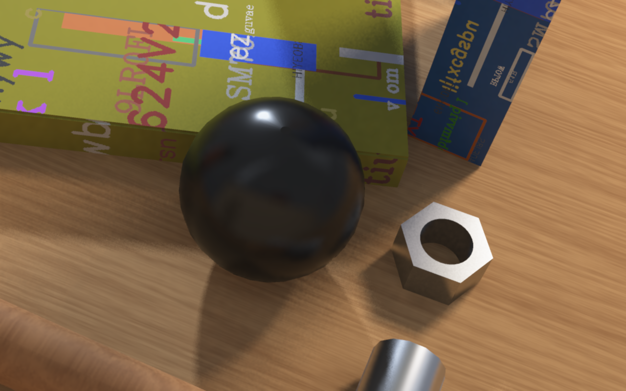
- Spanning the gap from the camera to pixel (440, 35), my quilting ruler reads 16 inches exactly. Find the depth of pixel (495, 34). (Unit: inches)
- 12.7 inches.
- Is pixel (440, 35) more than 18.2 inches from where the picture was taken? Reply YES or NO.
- NO.
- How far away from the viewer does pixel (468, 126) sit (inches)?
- 14 inches.
